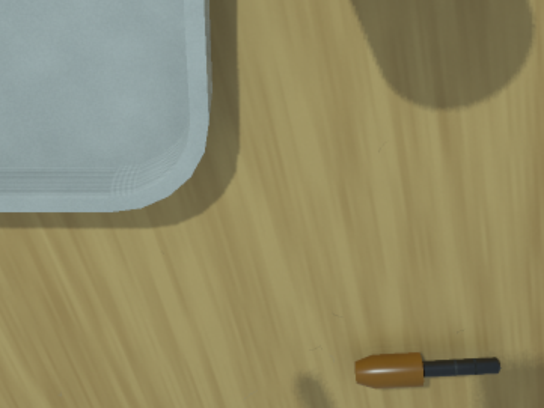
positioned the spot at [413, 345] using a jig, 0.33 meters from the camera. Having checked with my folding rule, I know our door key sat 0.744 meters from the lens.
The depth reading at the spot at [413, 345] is 0.33 meters.
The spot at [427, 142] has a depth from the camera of 0.277 meters.
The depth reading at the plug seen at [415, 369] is 0.322 meters.
